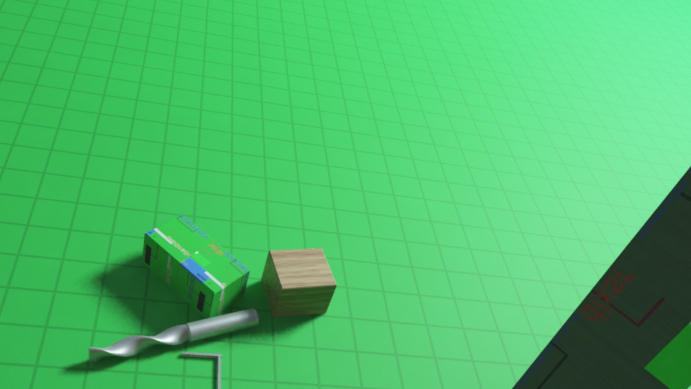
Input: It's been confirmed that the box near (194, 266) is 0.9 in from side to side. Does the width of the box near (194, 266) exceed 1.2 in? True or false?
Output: false
